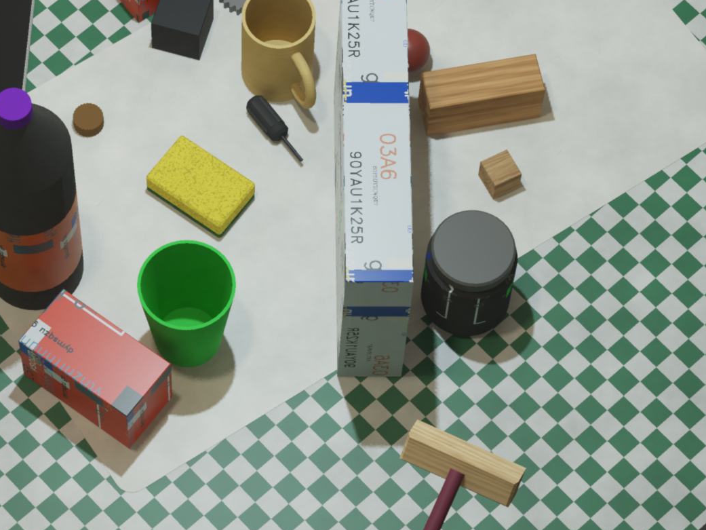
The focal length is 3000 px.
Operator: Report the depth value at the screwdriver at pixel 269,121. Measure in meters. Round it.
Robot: 2.8 meters.
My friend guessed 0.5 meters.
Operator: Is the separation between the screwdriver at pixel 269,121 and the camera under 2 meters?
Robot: No.
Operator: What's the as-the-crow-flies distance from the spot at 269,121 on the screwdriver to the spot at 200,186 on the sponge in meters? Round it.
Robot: It comes to 0.1 meters.
